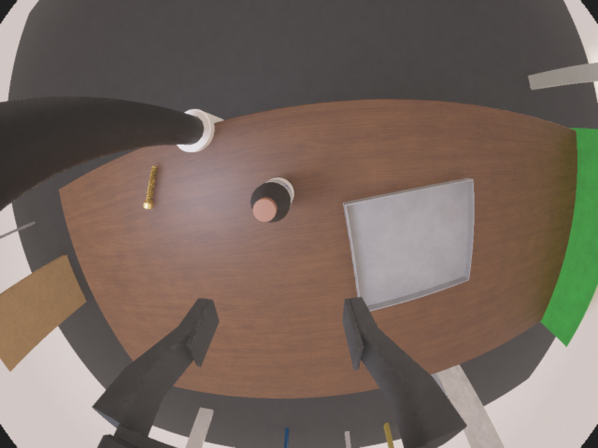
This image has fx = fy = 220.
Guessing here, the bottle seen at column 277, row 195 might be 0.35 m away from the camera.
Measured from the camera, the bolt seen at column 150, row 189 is 0.427 m away.
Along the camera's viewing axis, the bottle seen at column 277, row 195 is 0.309 m out.
